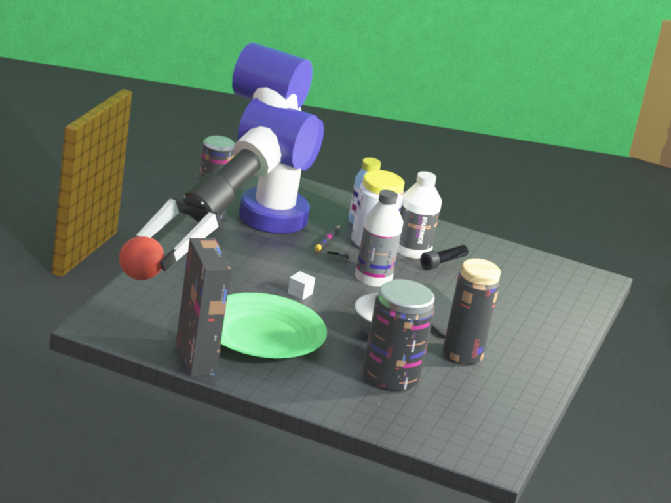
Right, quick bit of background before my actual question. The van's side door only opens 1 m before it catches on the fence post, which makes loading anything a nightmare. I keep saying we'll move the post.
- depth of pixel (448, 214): 5.26 m.
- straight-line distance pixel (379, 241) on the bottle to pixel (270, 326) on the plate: 0.25 m.
